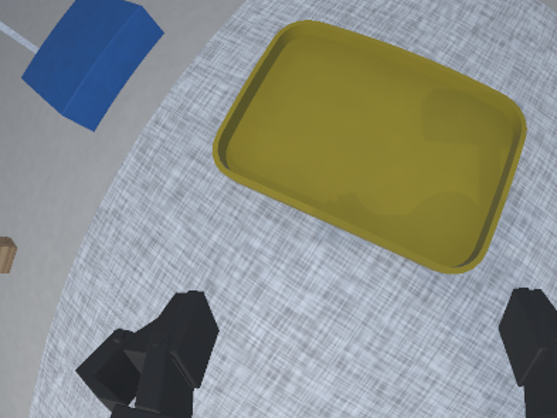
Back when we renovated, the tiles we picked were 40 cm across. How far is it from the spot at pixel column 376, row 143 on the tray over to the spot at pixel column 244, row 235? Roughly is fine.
Approximately 14 cm
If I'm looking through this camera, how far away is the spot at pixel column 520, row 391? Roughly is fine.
Approximately 22 cm
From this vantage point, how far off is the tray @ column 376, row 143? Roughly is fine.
Approximately 28 cm
